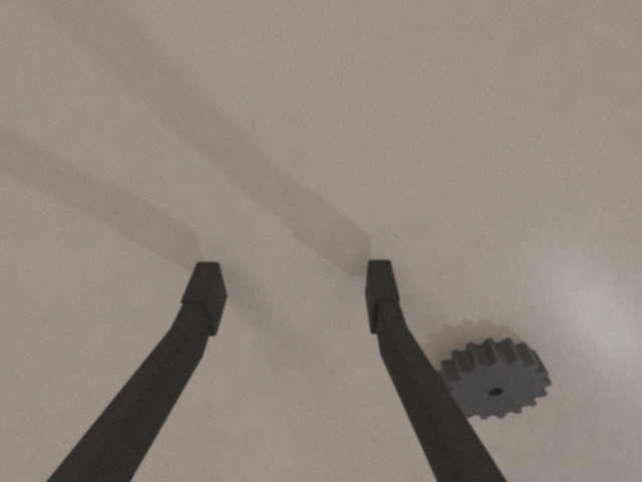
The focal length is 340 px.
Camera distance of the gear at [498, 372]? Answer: 14.5 centimeters.
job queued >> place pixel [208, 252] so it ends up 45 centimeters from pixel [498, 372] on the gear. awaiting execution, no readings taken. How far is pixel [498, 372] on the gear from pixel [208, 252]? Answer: 12.9 centimeters.
